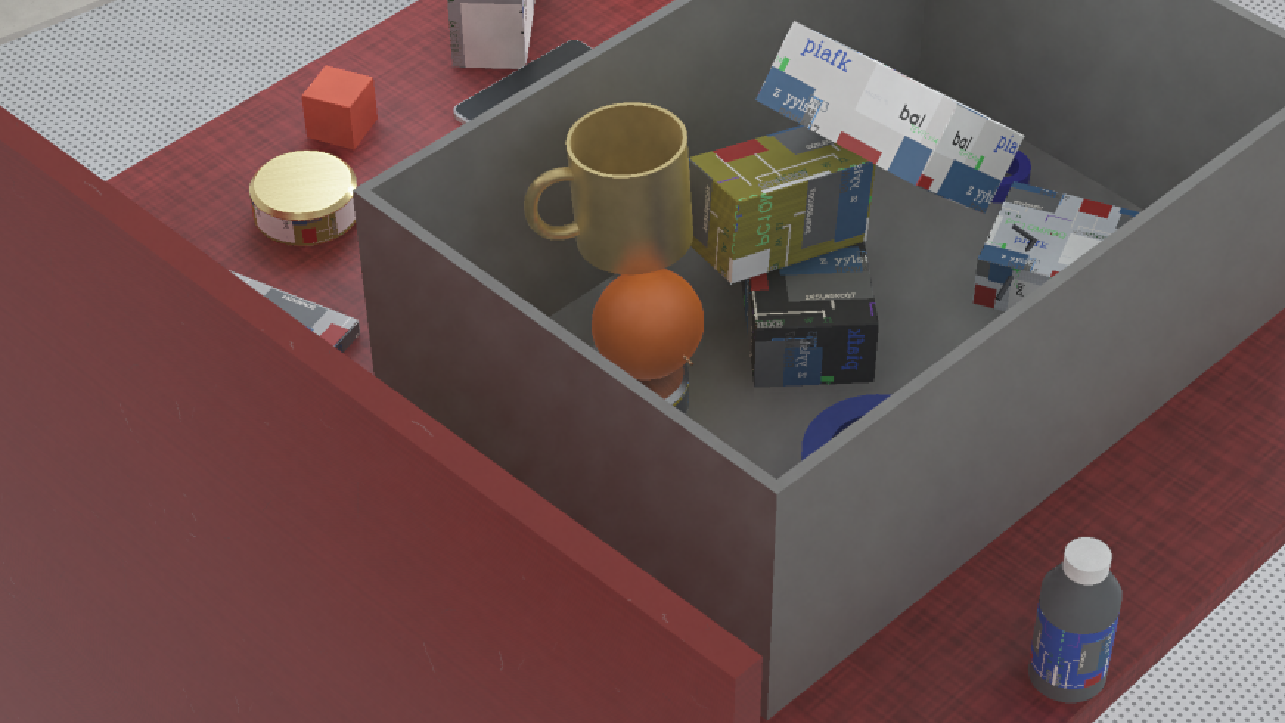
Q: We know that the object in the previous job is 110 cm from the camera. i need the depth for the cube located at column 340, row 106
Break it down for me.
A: Physical size ~ 6.5 cm
Edge pixels: (301, 98), (377, 117)
Size in pixels = sqrt((377 - 301)**2 + (117 - 98)**2) = 78 px
Focal length ~ 2550 px
Depth = focal length * physical size / size in pixels = 2550 * 6.5 / 78 = 212.5 cm
